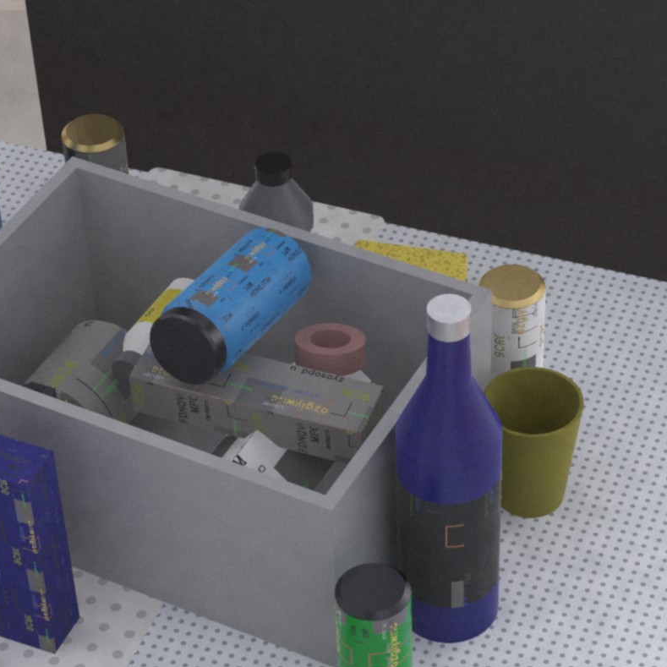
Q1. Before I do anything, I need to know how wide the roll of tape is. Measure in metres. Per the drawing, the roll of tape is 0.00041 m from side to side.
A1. I think there's been a mix-up: it looks like 0.05 m, not 0.00041 m.

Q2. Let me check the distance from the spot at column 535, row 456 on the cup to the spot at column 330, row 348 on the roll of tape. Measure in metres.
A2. 0.18 m

